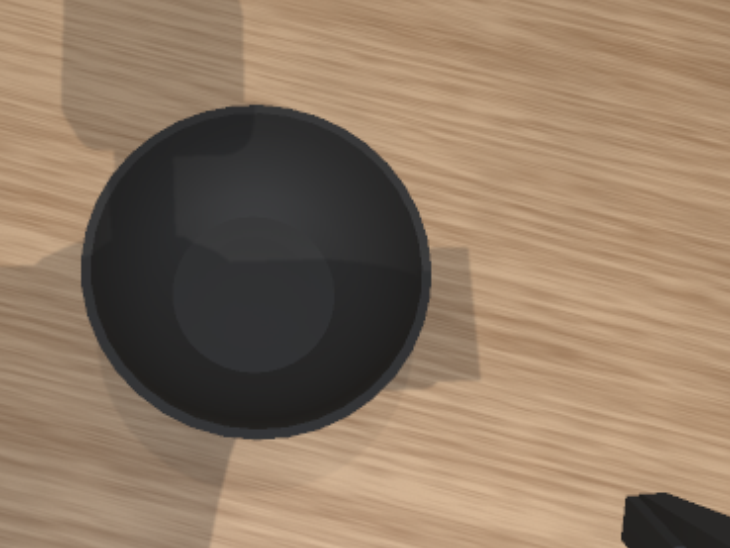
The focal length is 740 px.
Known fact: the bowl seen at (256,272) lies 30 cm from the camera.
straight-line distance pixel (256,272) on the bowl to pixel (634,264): 16 cm.
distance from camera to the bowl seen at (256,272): 30 cm.
